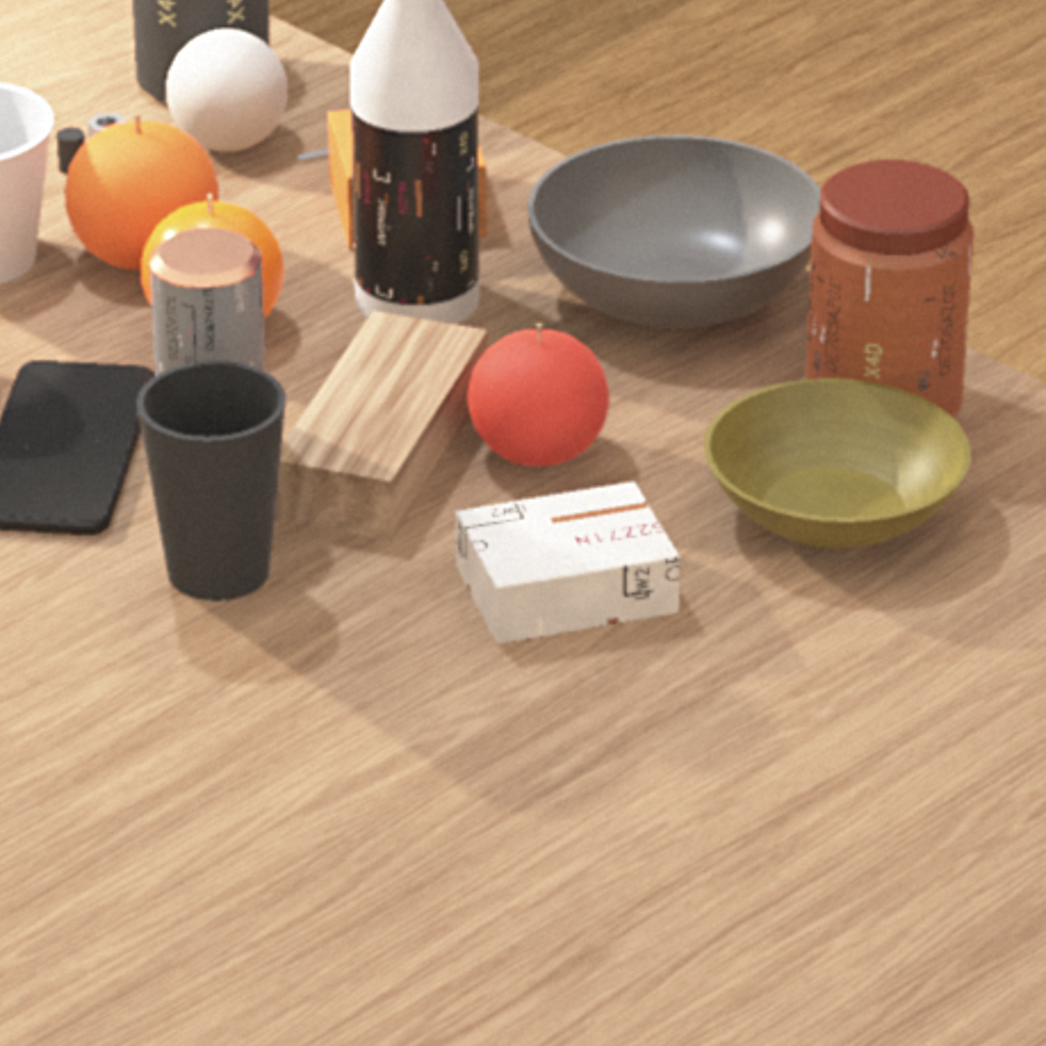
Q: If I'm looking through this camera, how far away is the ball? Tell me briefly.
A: I'd estimate 2.38 m.
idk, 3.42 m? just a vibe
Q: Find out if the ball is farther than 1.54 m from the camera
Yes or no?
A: Yes.
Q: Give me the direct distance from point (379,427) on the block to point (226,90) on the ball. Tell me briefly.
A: Around 0.33 m, point to point.
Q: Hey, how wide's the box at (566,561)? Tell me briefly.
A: Something like 0.1 m.
